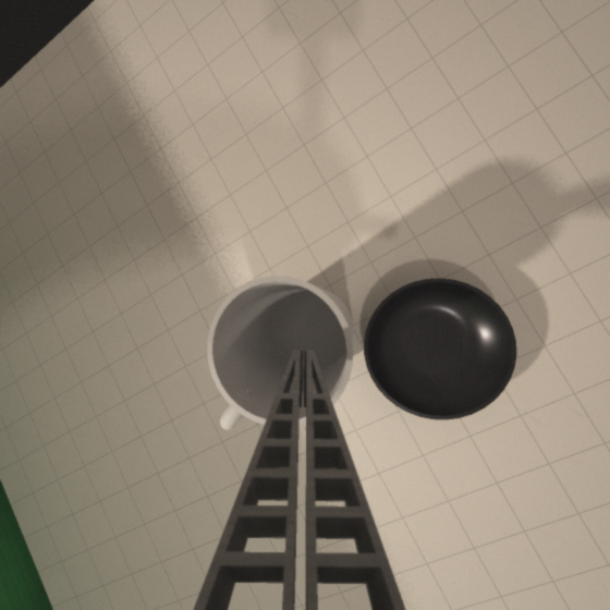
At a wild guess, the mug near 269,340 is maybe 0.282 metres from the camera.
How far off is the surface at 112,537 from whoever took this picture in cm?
27.5 cm
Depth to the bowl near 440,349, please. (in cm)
20.9 cm
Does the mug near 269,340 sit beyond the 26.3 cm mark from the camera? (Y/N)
N
